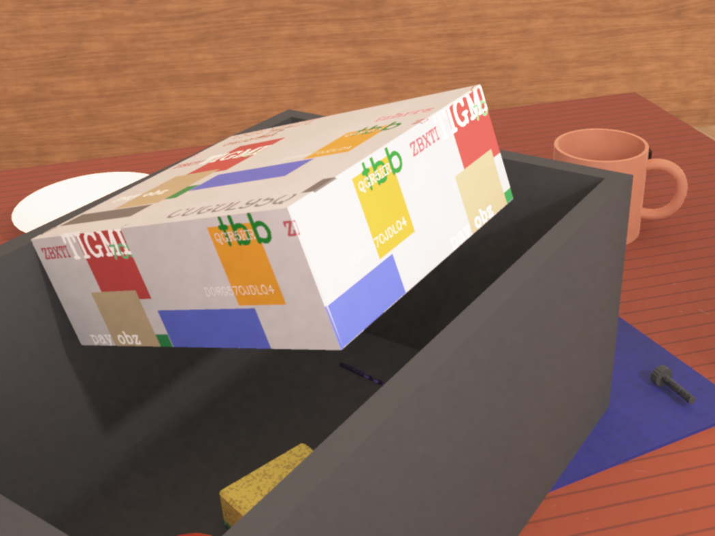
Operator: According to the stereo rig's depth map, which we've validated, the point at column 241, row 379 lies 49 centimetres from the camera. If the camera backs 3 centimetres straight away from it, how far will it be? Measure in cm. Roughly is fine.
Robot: 52 centimetres
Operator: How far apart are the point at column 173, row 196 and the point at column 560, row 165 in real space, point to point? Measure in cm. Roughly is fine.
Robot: ~18 centimetres
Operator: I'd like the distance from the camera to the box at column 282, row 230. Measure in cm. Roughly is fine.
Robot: ~28 centimetres
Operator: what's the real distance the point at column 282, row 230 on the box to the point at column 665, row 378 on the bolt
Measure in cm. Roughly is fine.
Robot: ~27 centimetres
